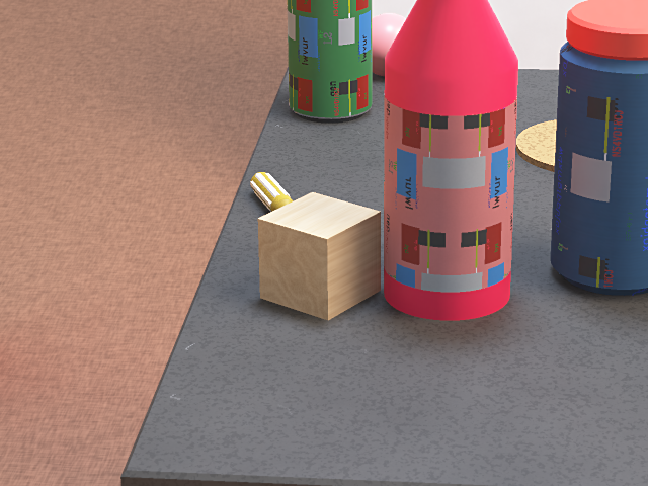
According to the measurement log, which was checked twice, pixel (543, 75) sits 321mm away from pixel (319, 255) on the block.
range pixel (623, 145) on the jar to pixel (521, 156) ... 171mm
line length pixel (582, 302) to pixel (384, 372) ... 96mm
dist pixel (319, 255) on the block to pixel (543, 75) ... 321mm
